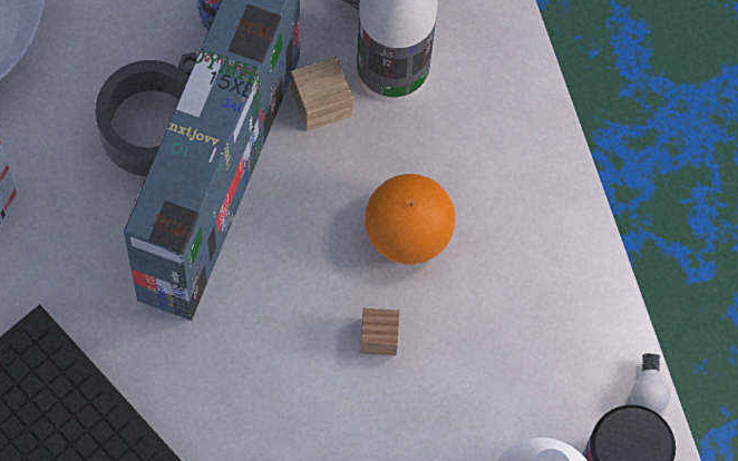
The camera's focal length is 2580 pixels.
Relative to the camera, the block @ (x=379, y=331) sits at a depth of 2.33 m.
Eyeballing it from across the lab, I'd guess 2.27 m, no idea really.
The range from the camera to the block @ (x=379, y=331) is 2.33 m.
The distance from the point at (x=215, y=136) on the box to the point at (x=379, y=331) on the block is 0.25 m.
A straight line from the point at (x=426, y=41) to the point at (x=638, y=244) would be 0.83 m long.
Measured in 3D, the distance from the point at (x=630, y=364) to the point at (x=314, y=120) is 0.37 m.
